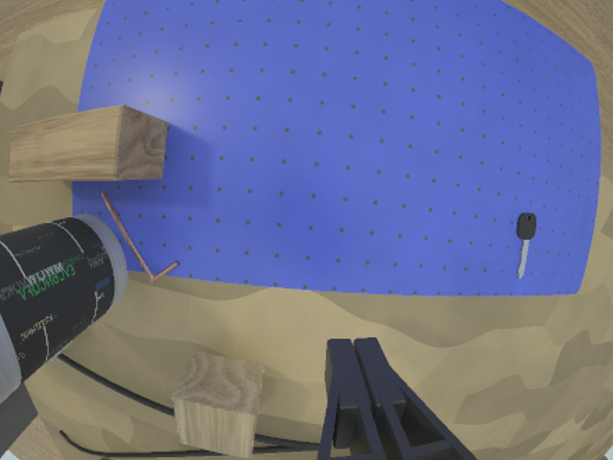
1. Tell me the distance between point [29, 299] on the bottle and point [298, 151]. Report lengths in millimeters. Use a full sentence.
The direct distance between point [29, 299] on the bottle and point [298, 151] works out to 147 mm.
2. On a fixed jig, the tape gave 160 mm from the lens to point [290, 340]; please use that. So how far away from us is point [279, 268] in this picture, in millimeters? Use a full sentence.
Measured from the camera, point [279, 268] is 151 mm away.
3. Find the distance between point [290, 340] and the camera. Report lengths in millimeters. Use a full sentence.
The distance between the lens and point [290, 340] is 160 mm.
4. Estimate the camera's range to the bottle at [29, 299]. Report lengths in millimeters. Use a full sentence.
The range from the camera to the bottle at [29, 299] is 69 mm.
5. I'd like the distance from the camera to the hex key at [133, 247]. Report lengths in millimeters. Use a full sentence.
The depth of the hex key at [133, 247] is 144 mm.
